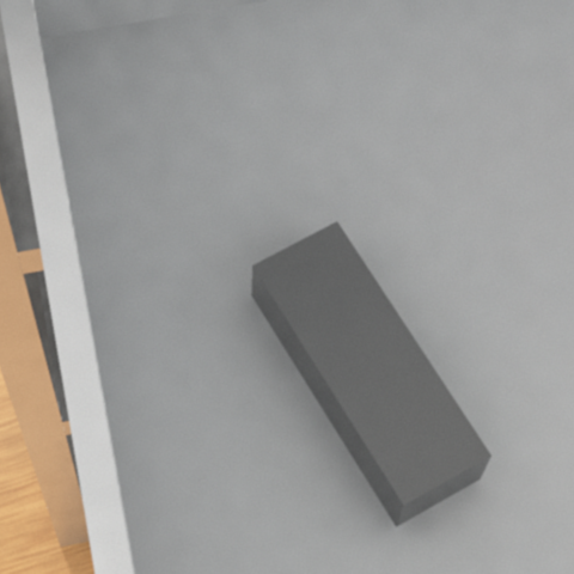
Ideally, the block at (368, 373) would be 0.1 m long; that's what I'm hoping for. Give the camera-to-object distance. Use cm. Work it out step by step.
Actual size ≈ 8.3 cm
Endpoints: (291, 247), (447, 496)
Size in pixels = √((447 - 291)² + (496 - 247)²) = 294 px
Focal length ≈ 1720 px
Depth = focal length × actual size / size in pixels = 1720 × 8.3 / 294 = 48.6 cm
